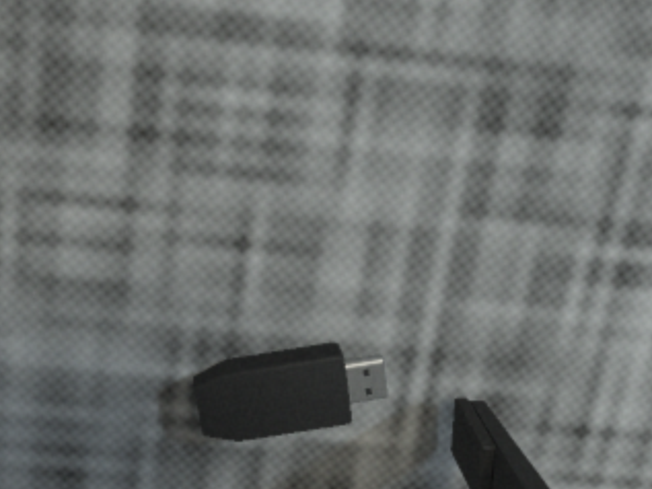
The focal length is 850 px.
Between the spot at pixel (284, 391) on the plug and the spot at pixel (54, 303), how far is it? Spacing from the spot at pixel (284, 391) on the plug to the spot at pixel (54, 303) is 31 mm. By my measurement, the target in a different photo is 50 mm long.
31 mm
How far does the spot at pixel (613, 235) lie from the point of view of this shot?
112 mm
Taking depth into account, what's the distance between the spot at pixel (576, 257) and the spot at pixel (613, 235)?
5 mm
